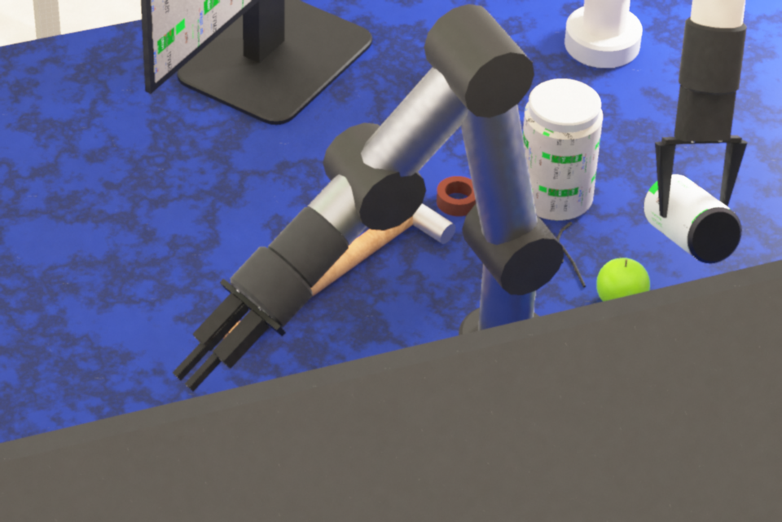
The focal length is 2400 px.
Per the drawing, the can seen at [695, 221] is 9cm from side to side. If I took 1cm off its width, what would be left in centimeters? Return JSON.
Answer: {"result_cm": 8}
